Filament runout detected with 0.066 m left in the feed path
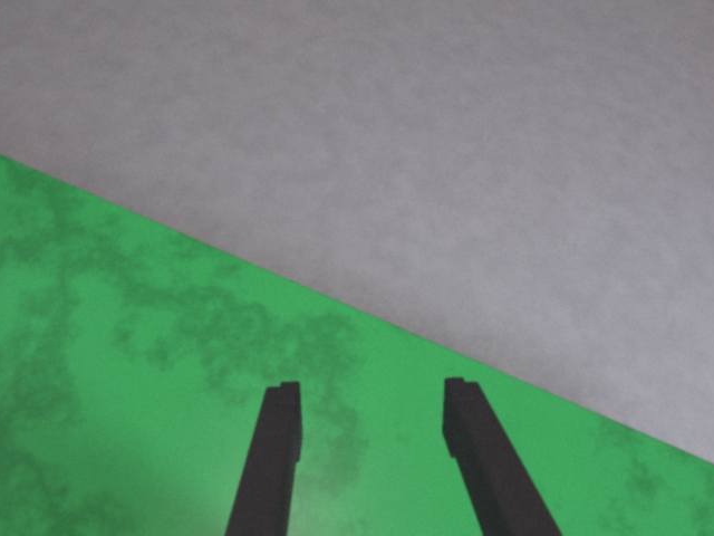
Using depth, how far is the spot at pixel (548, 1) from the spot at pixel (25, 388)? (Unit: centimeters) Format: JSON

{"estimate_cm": 205.5}

